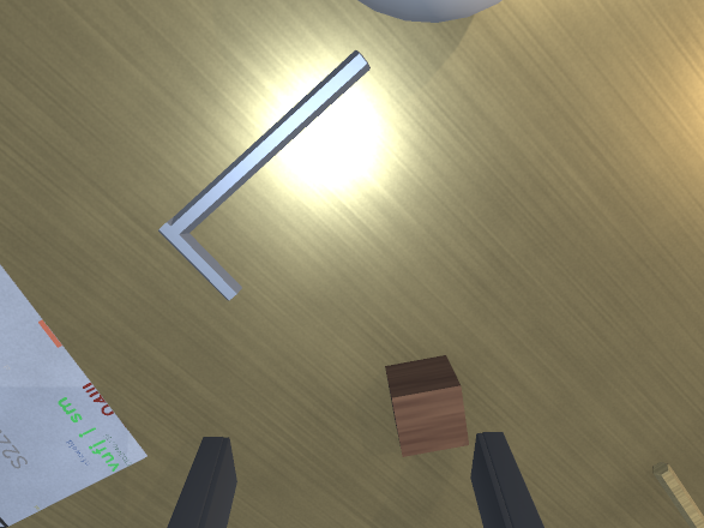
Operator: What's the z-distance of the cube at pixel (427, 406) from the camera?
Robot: 130mm
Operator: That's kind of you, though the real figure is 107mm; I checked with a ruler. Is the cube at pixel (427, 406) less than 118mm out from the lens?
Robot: Yes
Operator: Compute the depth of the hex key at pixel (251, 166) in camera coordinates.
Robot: 103mm
